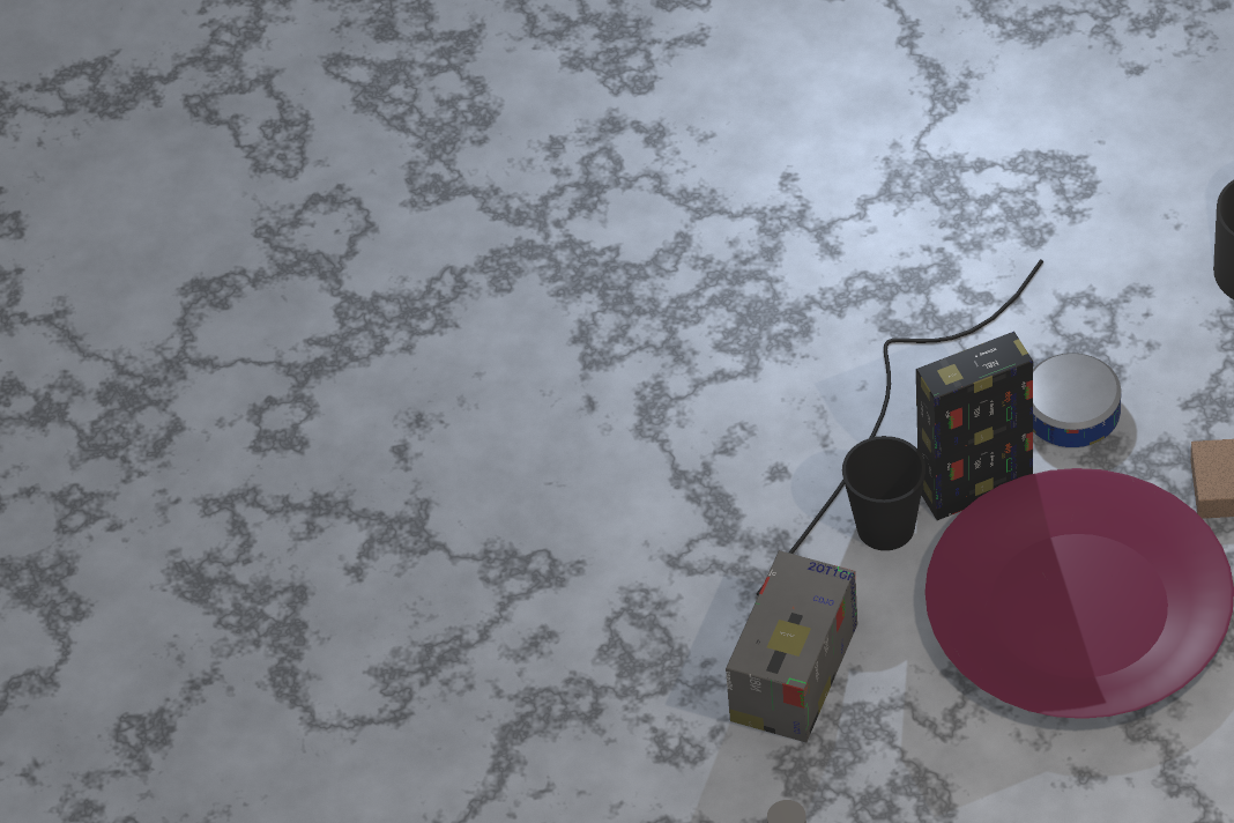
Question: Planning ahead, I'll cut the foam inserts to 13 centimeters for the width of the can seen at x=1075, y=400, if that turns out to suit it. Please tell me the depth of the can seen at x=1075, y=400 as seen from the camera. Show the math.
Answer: True size ~ 7.6 cm
Opposite edges: (1033, 400), (1120, 400)
Size in pixels = 1120 - 1033 = 87 px
Focal length ~ 4730 px
Distance = focal length * true size / size in pixels = 4730 * 7.6 / 87 = 413.2 cm
